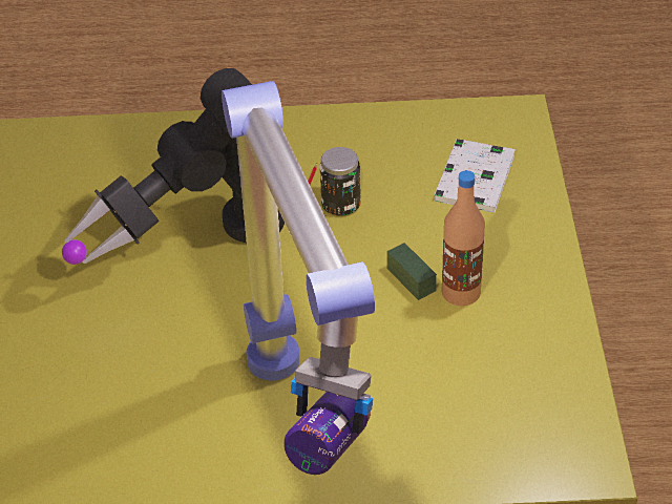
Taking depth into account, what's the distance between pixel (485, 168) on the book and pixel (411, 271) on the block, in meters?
0.37
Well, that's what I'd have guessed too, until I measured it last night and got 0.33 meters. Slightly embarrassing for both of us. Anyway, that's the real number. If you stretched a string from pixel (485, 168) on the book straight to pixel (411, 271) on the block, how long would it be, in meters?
0.33
